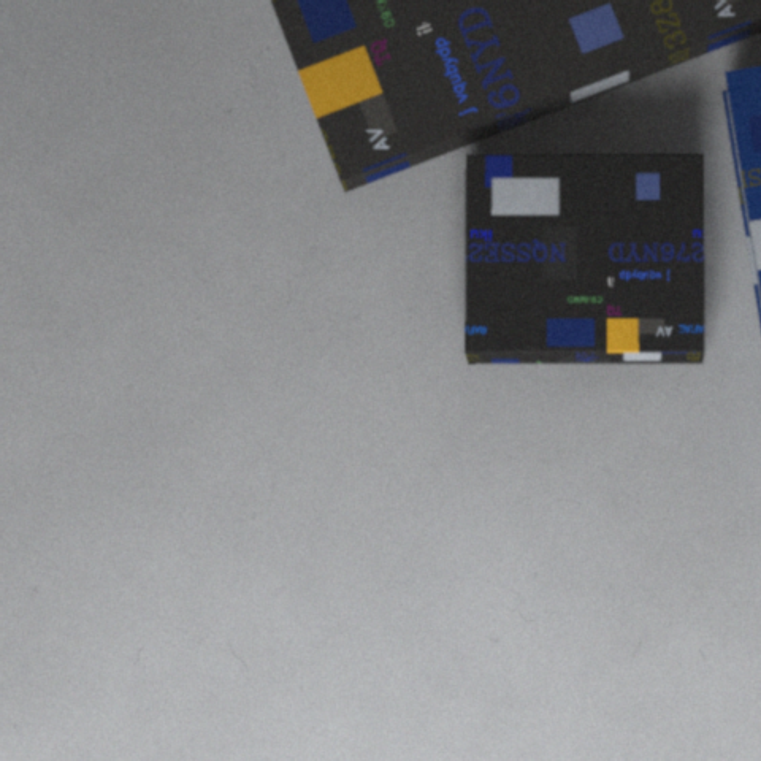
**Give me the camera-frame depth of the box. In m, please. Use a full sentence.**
The camera depth at the box is 1.178 metres.

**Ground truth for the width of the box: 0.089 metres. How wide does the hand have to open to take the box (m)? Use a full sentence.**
Measured across, the box comes to 0.089 metres.

